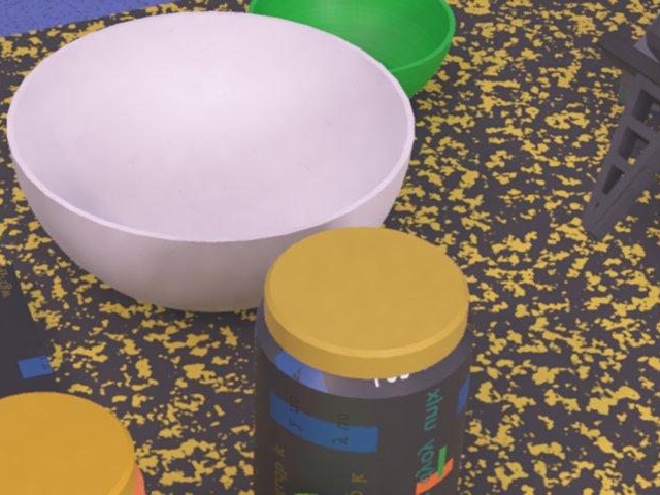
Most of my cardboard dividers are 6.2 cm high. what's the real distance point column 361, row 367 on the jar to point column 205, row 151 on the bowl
29.7 cm
